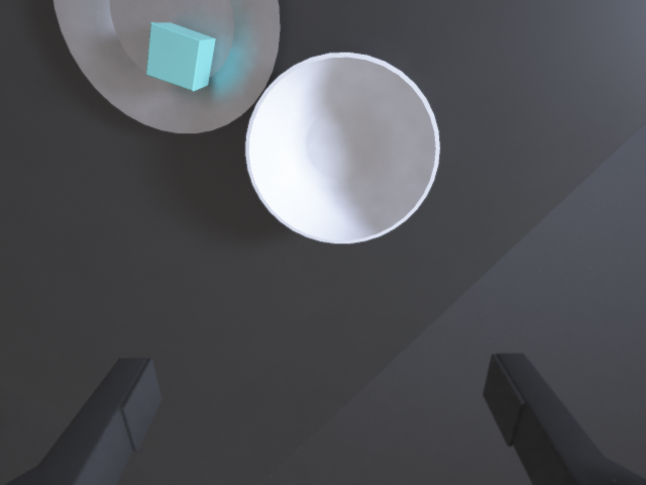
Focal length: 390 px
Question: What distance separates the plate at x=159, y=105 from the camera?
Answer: Maybe 0.335 meters.

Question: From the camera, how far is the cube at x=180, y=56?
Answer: The depth is 0.287 meters.

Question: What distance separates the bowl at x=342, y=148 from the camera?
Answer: The bowl at x=342, y=148 sits about 0.35 meters away.

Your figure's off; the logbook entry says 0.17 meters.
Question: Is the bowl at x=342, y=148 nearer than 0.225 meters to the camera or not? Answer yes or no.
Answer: yes

